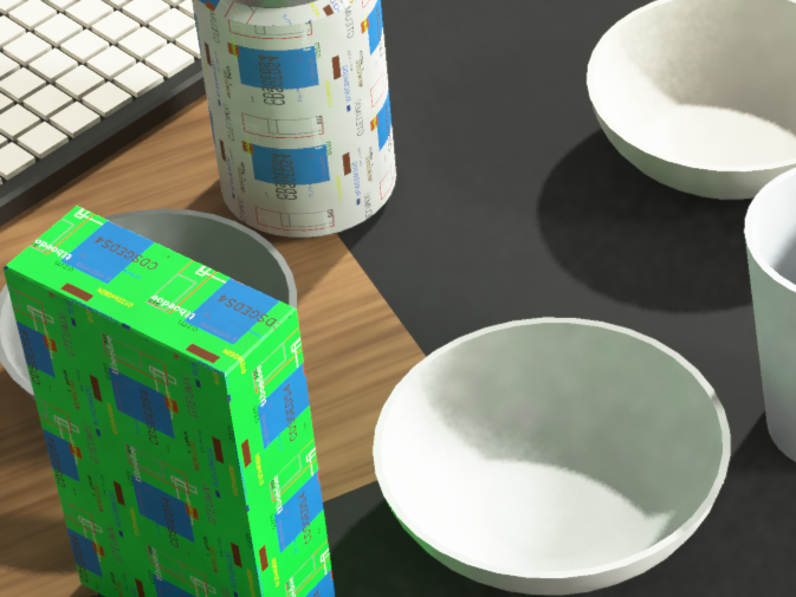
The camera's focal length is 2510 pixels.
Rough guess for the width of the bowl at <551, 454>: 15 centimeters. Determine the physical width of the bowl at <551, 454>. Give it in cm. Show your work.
Depth ~ 95.1 cm
Edge pixels: (374, 456), (729, 456)
Size in pixels = 729 - 374 = 355 px
True size = depth * size in pixels / focal length = 95.1 * 355 / 2510 = 13.5 cm
